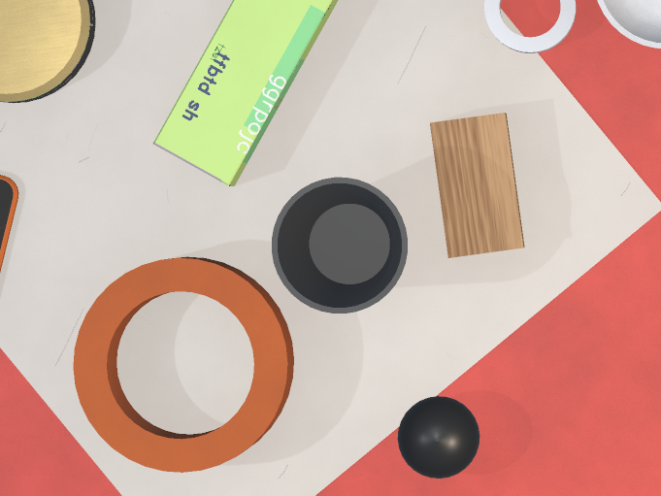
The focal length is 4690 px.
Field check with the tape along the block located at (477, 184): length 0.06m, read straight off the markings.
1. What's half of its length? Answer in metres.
0.03m
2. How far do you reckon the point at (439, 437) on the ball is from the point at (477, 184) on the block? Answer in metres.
~0.11m
